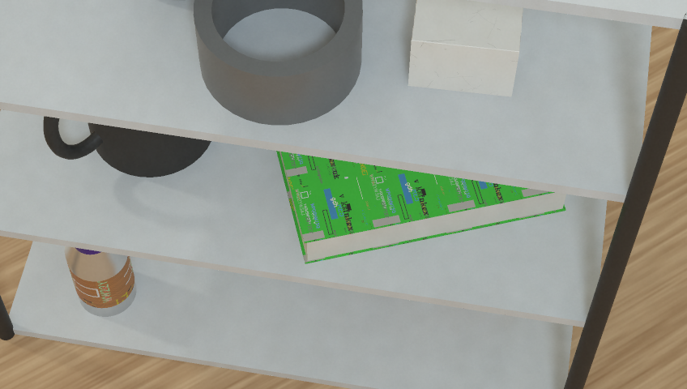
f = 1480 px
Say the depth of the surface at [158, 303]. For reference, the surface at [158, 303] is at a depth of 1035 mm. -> 1035 mm.
